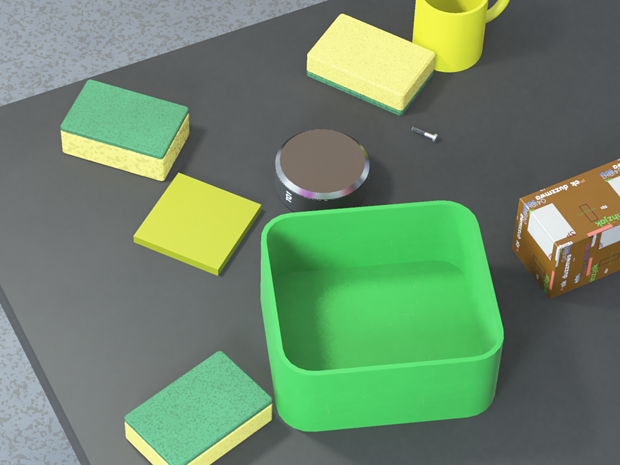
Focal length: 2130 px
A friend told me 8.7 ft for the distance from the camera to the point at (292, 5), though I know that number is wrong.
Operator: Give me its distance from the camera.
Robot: The range from the camera to the point at (292, 5) is 10 ft.
